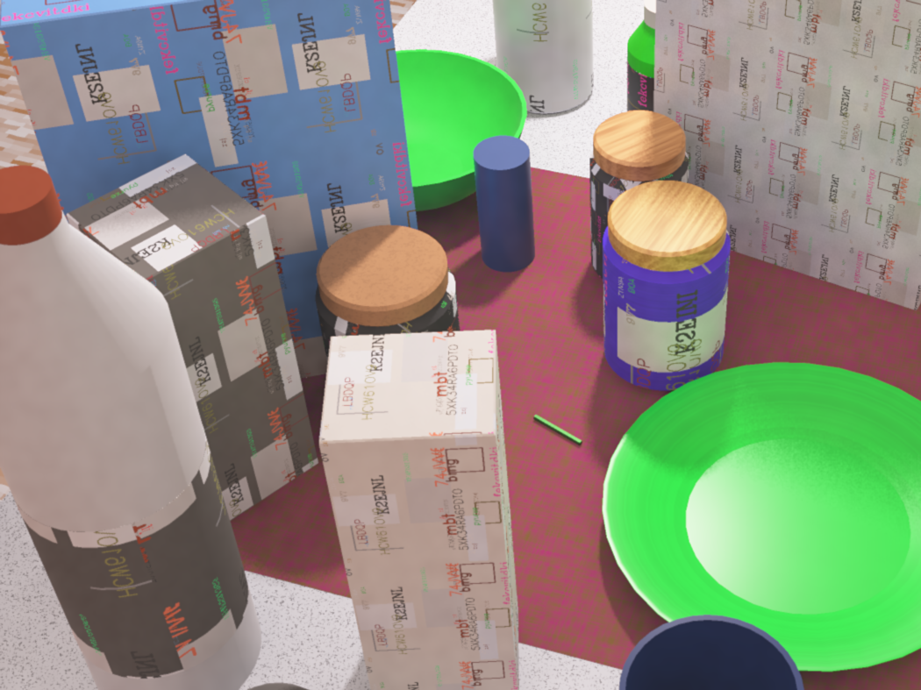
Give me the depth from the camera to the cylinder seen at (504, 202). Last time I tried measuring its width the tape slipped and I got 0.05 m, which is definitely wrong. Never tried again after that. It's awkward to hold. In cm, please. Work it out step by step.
Physical size ≈ 3.5 cm
Opposite edges: (477, 206), (531, 201)
Size in the image = √((531 − 477)² + (206 − 201)²) = 54 px
Focal length ≈ 1500 px
Depth = focal length × physical size / size in the image = 1500 × 3.5 / 54 = 97.2 cm
